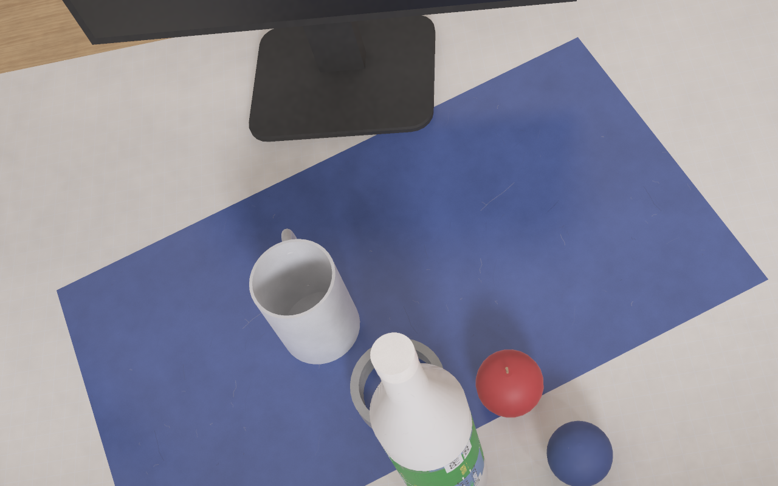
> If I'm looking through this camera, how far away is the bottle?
68.4 centimetres or so.
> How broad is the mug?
About 8 centimetres.
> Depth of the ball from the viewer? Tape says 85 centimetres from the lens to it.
Using the given value, 85 centimetres.
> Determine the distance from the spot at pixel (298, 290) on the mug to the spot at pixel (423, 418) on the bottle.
Straight line: 34.5 centimetres.
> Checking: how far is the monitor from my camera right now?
118.1 centimetres from the camera.
